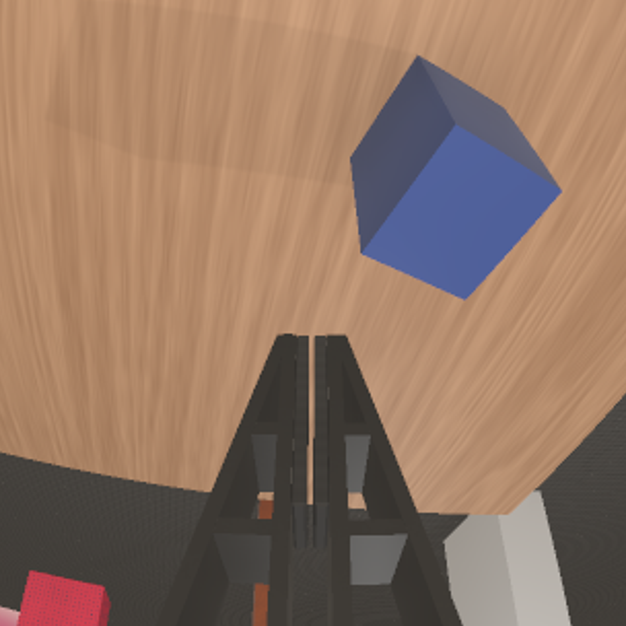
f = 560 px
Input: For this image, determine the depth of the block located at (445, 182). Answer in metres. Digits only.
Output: 0.142
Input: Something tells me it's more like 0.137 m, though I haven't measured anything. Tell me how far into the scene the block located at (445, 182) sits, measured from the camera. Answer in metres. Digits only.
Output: 0.142
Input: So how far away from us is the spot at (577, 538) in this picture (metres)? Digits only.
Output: 2.314
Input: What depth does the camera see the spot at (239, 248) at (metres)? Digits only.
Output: 0.232
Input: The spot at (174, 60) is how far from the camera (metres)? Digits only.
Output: 0.175
